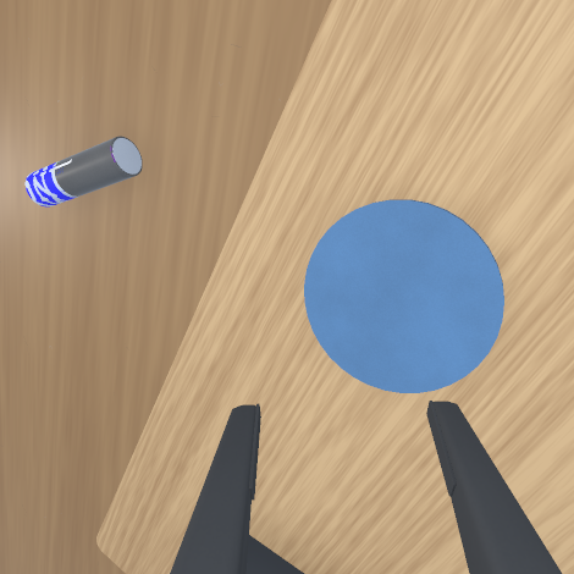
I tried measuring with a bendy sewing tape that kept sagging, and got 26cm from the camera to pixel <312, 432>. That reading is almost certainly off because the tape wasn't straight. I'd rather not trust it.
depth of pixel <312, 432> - 25cm
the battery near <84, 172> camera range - 25cm
